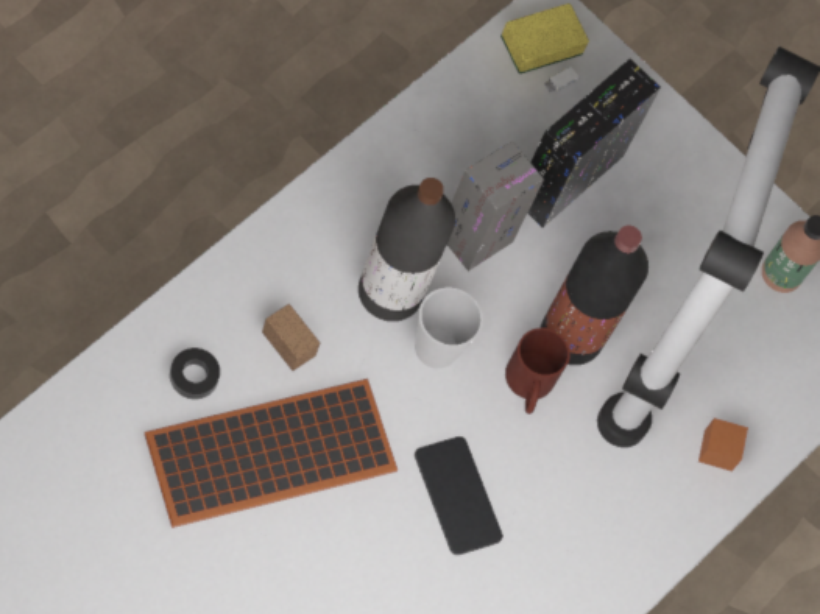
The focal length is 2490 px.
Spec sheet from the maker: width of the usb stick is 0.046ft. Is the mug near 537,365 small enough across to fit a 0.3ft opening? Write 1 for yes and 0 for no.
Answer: 1
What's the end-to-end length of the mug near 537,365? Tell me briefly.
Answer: That's around 0.3ft.
